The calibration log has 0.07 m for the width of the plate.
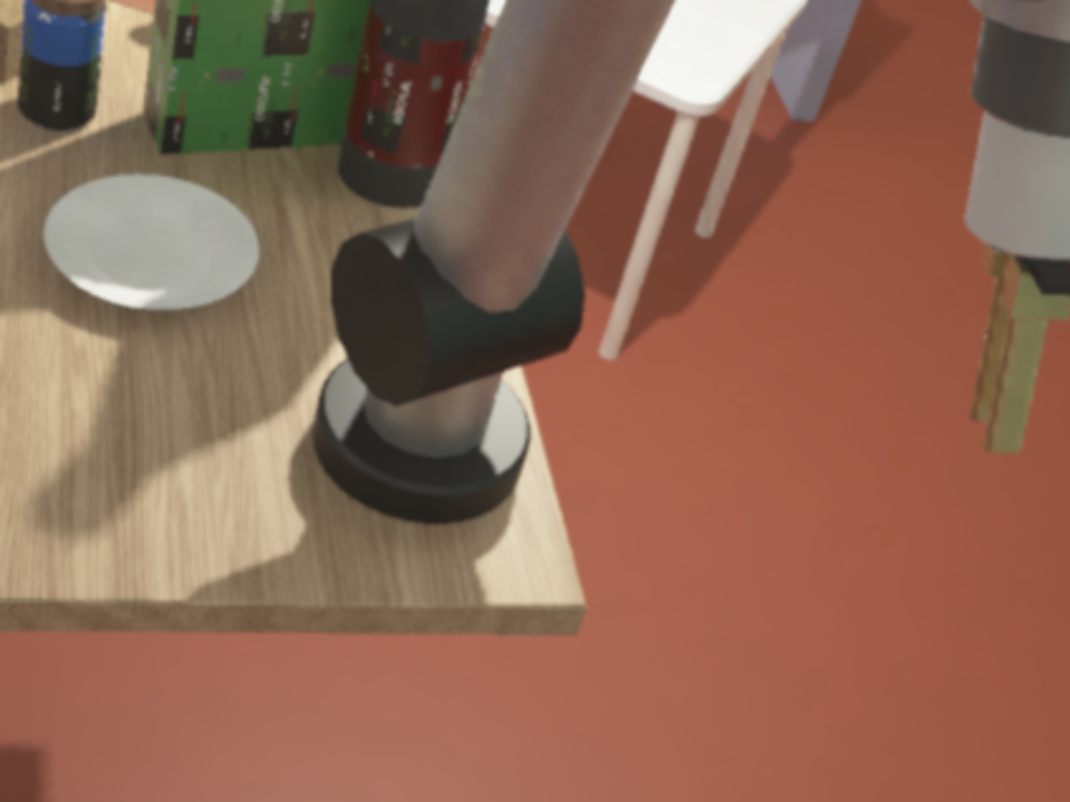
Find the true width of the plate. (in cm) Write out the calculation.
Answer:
Physical size ≈ 7.0 cm, as given
No estimate is needed, so the answer is 7.0 cm.
